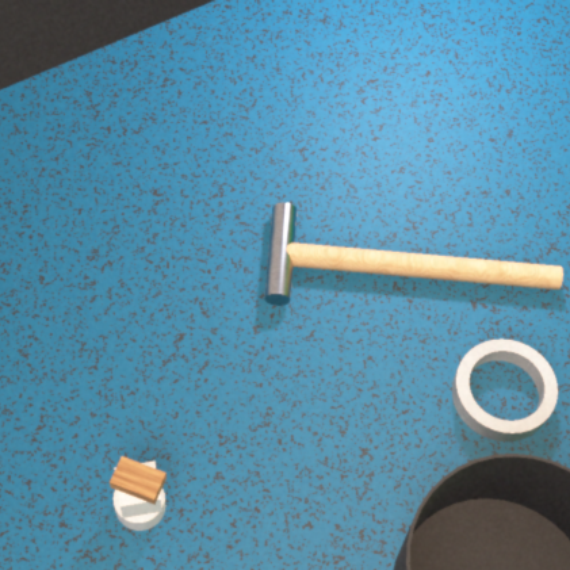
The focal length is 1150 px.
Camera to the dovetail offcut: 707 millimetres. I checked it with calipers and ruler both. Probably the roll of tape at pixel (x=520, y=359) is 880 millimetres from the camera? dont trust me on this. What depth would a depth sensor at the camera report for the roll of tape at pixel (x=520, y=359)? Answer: about 1163 millimetres
